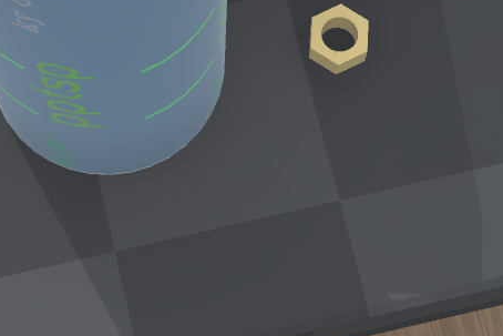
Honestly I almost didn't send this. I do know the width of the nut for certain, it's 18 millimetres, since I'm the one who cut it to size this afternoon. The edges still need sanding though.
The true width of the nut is 18 millimetres.
